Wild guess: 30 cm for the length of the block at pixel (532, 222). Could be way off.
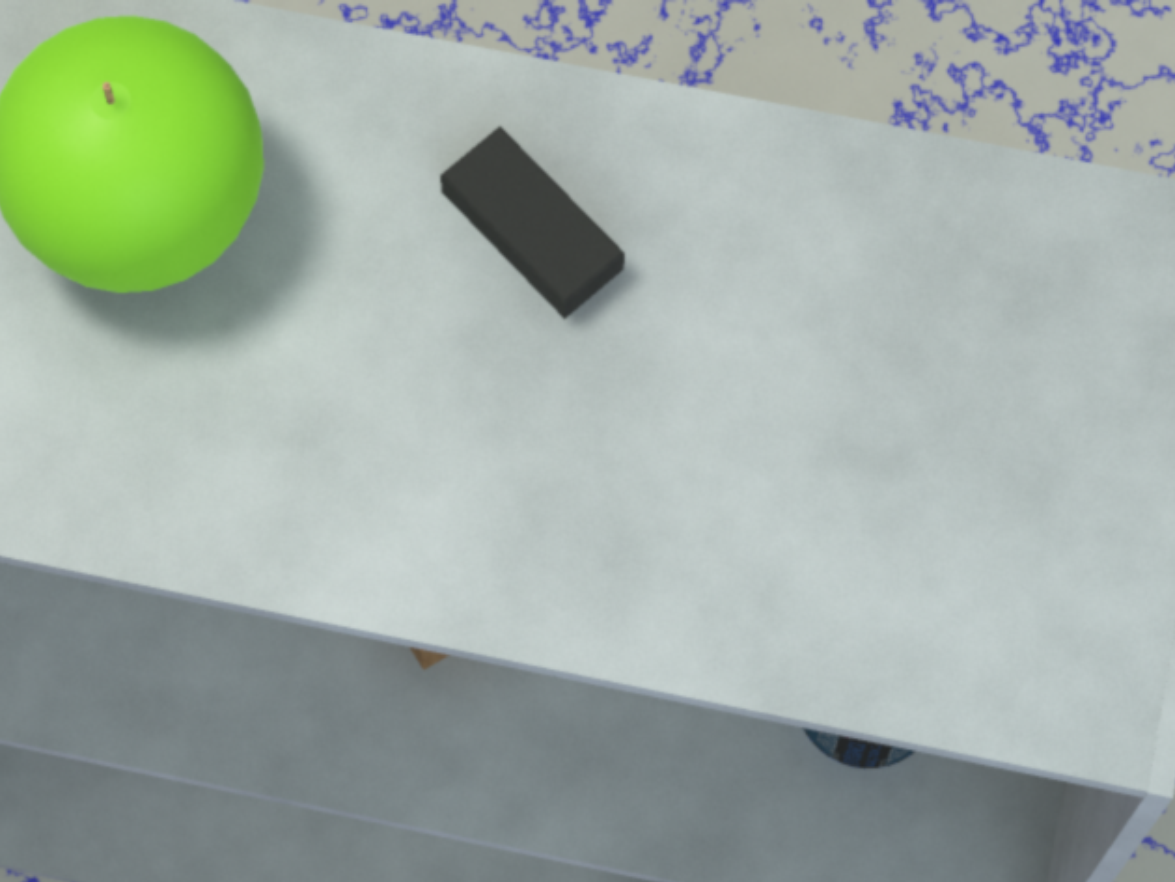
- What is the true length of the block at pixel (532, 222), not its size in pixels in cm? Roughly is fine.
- 6 cm
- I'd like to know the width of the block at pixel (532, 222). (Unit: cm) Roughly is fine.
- 3 cm
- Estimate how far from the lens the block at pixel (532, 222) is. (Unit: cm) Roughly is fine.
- 108 cm
